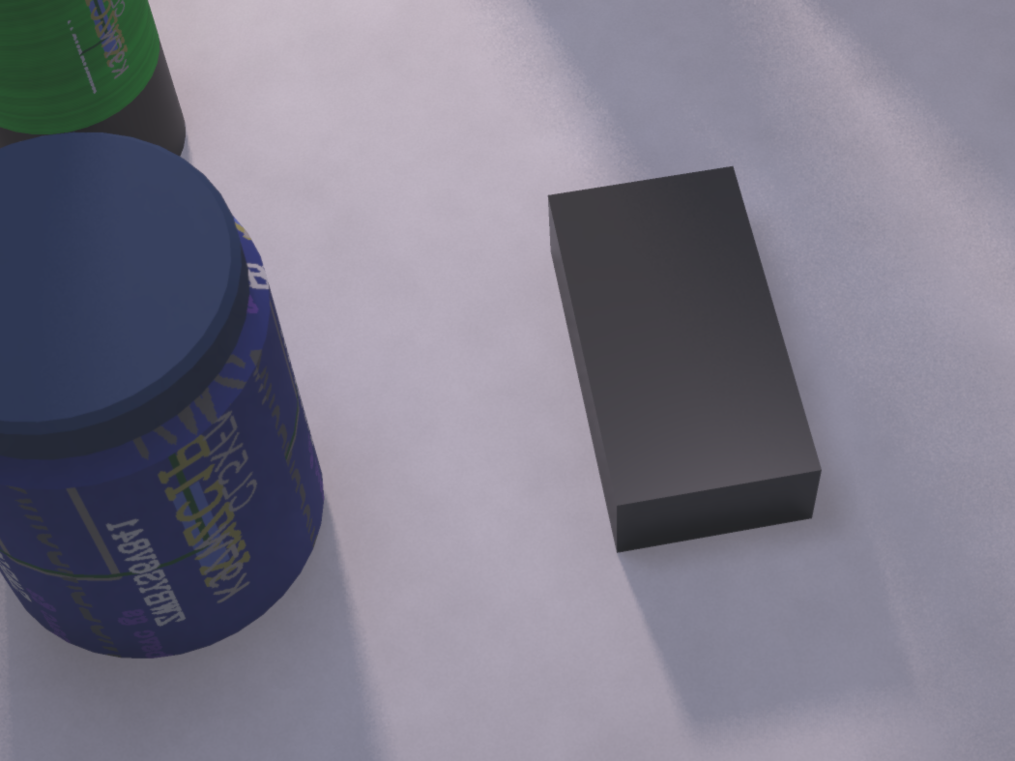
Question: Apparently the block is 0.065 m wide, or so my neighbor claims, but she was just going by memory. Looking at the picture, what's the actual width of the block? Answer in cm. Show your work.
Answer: Depth ≈ 51.0 cm
Edges: (579, 378), (781, 334)
Size in the image = √((781 − 579)² + (378 − 334)²) = 207 px
Focal length ≈ 1850 px
Real size = depth × size in the image / focal length = 51.0 × 207 / 1850 = 5.7 cm
